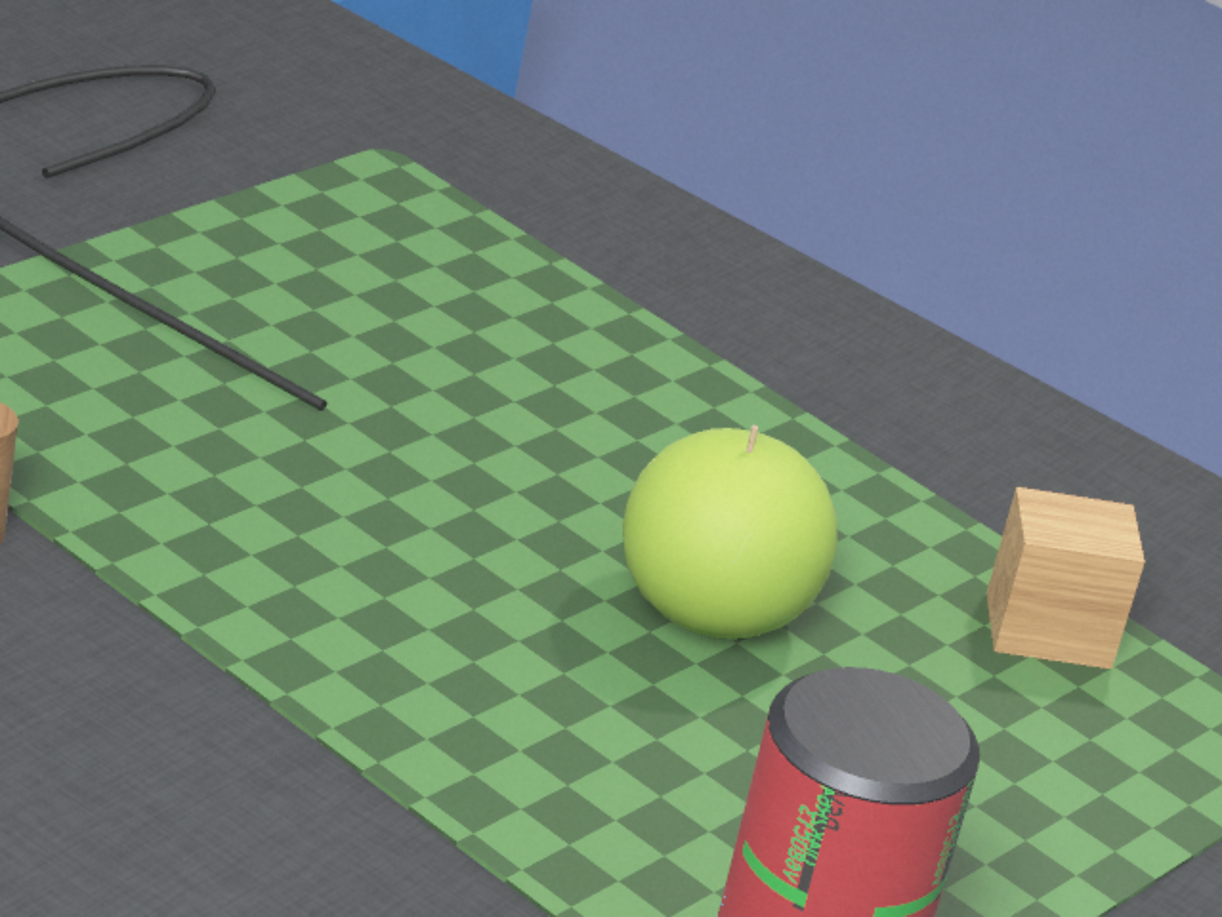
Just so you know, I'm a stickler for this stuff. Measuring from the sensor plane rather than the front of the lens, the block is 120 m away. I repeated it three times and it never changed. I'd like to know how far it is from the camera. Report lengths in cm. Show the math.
120 m can't be right, so I'll go by the picture.
Physical size ≈ 5.4 cm
Opposite edges: (995, 567), (1134, 589)
Apparent size = √((1134 − 995)² + (589 − 567)²) = 141 px
Focal length ≈ 3830 px
Depth = focal length × physical size / apparent size = 3830 × 5.4 / 141 = 146.7 cm
